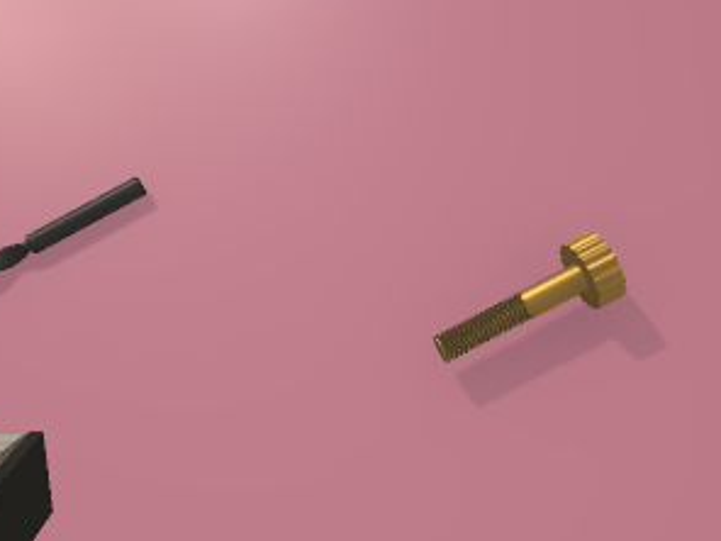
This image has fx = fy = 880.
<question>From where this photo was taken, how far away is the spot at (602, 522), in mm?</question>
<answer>About 217 mm</answer>
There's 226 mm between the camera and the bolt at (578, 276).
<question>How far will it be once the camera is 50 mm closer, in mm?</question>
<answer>176 mm</answer>
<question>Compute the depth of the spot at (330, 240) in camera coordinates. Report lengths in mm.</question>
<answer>About 249 mm</answer>
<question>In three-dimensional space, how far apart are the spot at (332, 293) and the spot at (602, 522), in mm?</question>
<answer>About 91 mm</answer>
